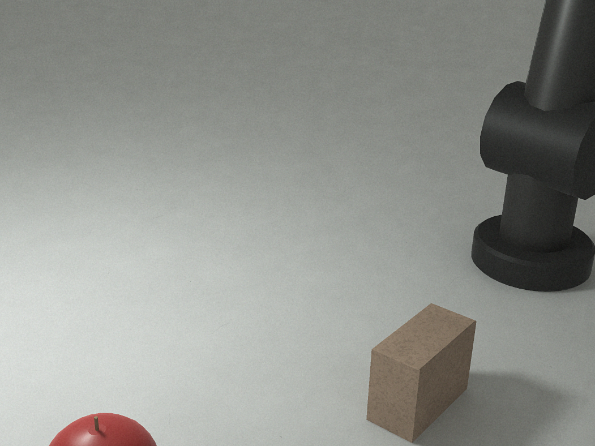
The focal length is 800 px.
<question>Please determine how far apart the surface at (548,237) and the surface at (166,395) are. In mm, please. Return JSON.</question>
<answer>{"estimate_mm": 443}</answer>
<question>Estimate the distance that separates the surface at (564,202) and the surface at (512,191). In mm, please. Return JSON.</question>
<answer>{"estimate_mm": 55}</answer>
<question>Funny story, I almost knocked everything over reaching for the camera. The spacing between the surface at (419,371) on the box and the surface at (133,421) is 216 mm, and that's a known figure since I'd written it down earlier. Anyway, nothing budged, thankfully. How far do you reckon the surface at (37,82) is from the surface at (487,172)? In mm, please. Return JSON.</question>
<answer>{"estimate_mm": 888}</answer>
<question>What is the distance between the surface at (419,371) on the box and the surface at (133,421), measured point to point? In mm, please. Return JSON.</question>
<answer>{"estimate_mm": 216}</answer>
